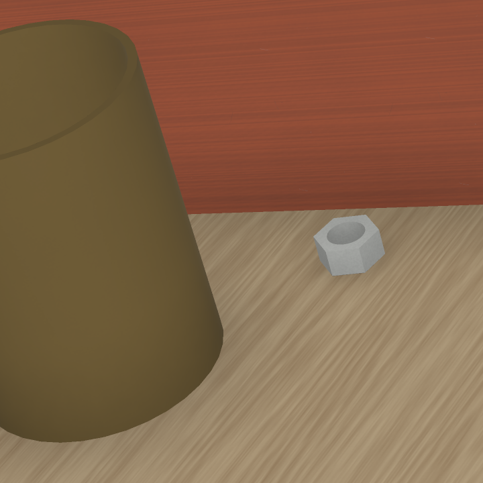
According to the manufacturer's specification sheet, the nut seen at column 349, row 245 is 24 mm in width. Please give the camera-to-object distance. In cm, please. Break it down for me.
Actual size = 2.4 cm (your figure)
Edge pixels: (318, 253), (380, 237)
Size in the image = sqrt((380 - 318)**2 + (253 - 237)**2) = 64 px
Focal length ~ 2190 px
Distance = focal length * actual size / size in the image = 2190 * 2.4 / 64 = 82.1 cm
